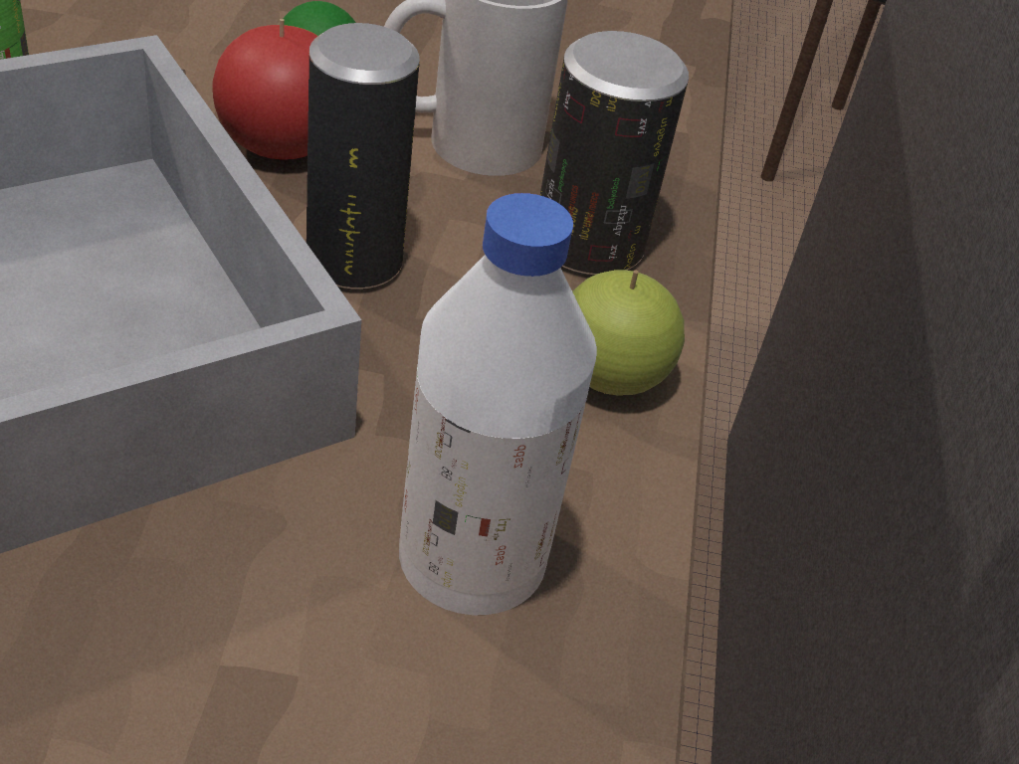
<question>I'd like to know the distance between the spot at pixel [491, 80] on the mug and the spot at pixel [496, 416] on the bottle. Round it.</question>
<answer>It's about 33 cm.</answer>
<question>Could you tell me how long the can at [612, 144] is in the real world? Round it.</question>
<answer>It comes to about 13 cm.</answer>
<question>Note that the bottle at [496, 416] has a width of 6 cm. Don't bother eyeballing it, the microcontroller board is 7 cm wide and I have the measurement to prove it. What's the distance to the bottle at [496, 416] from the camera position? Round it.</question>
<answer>42 cm from the camera.</answer>
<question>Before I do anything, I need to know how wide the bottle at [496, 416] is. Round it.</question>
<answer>6 cm</answer>
